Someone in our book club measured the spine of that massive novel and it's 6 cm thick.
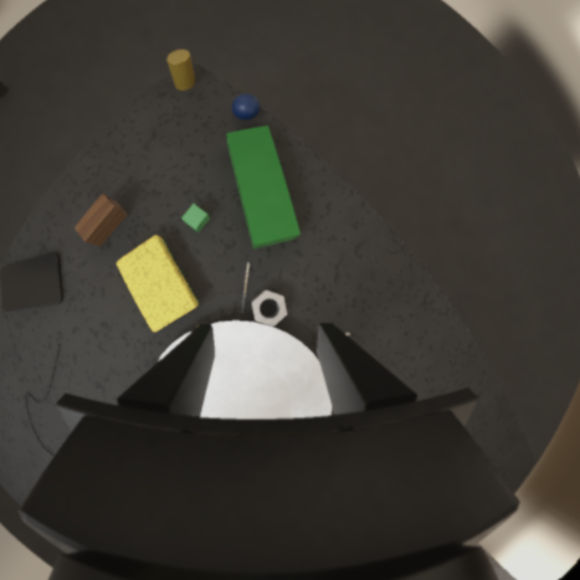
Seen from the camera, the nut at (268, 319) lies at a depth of 31.2 cm.
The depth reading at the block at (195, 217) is 29.1 cm.
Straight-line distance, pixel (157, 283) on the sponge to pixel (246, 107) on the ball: 25.7 cm.
